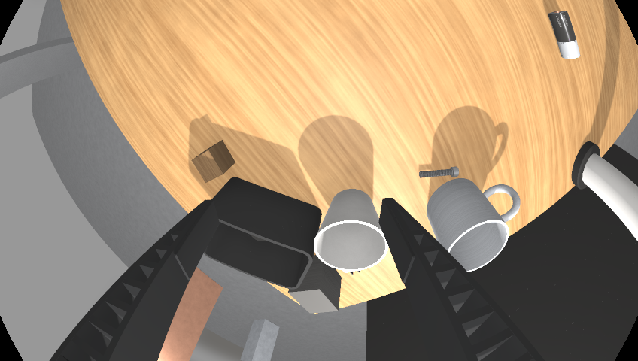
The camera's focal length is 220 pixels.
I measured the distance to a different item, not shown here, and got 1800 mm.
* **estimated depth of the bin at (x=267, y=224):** 230 mm
